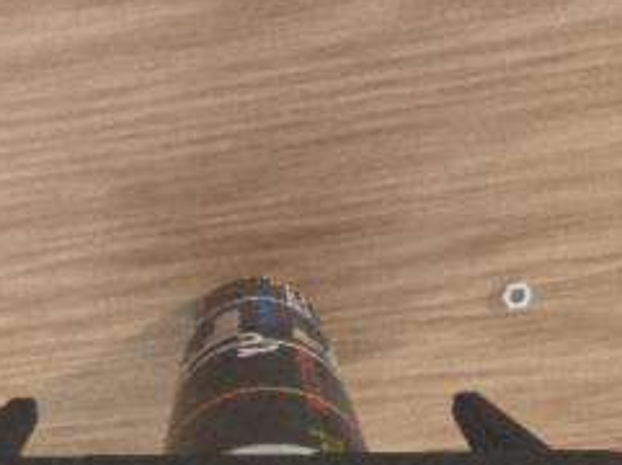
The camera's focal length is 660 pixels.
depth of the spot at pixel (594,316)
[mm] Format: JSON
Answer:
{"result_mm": 272}
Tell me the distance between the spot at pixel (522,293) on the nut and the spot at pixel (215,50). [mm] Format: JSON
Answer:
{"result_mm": 147}
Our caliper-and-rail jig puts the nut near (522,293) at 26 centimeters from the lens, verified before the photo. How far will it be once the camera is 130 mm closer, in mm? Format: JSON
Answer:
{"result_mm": 130}
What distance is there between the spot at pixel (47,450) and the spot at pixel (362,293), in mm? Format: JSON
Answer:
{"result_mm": 142}
